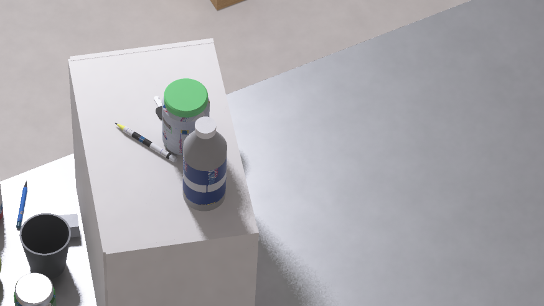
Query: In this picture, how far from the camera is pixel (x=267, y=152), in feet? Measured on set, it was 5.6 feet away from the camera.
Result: 5.6 feet
